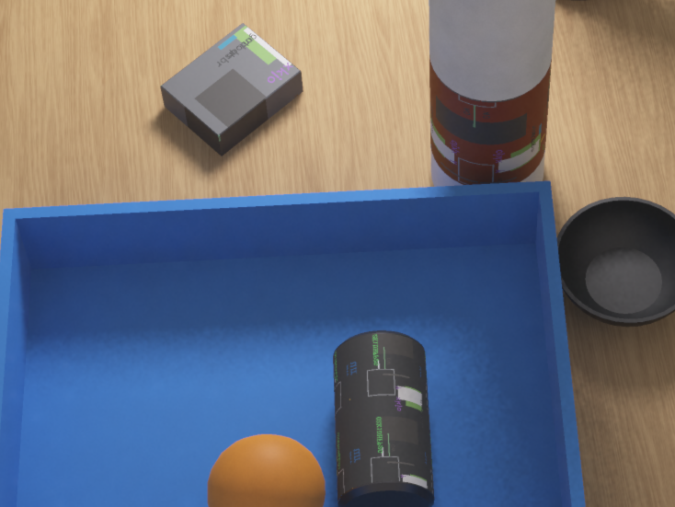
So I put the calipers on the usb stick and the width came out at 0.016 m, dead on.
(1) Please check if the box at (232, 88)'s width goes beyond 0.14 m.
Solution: No
